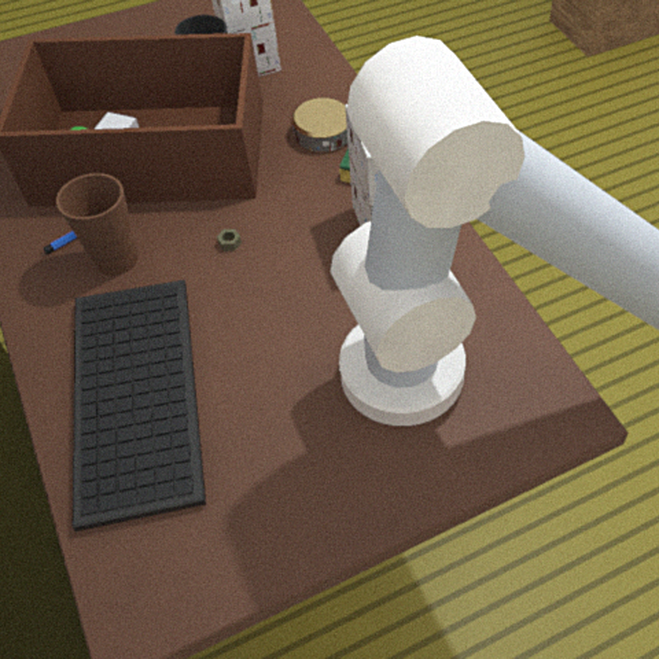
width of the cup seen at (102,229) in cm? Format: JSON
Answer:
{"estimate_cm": 6.6}
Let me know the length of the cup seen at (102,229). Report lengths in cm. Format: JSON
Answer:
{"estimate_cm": 12.3}
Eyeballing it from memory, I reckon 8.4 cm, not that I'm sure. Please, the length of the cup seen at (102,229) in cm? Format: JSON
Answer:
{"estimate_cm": 12.3}
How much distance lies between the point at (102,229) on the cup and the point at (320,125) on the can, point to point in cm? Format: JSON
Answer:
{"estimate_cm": 34.6}
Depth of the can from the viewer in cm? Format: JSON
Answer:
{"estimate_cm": 116.2}
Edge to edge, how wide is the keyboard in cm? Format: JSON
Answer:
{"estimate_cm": 12.9}
